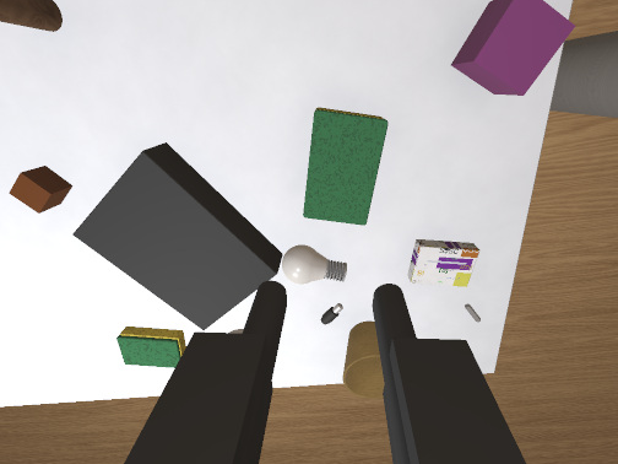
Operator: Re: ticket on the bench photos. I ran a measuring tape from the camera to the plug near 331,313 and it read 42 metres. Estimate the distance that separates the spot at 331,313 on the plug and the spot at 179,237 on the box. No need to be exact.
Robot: Around 0.22 metres.
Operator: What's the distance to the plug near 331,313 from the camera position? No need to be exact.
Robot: It looks closer to 0.43 metres, so I'd double-check that 42 metres.
